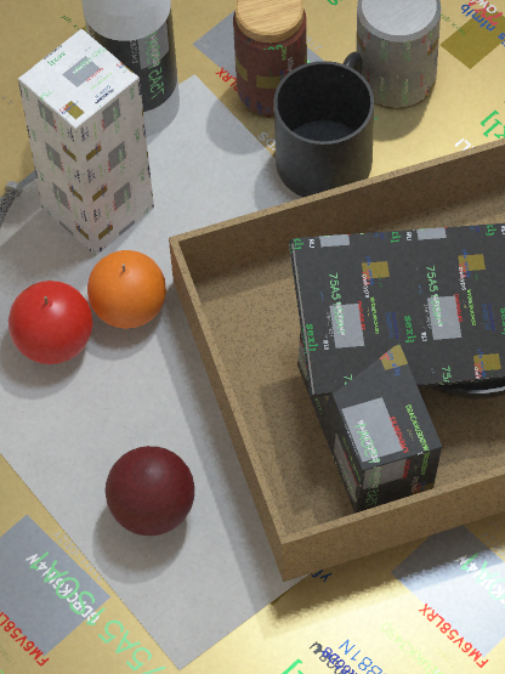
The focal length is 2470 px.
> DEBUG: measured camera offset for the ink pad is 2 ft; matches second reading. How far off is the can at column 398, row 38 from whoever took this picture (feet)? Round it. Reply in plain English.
7 ft, roughly.
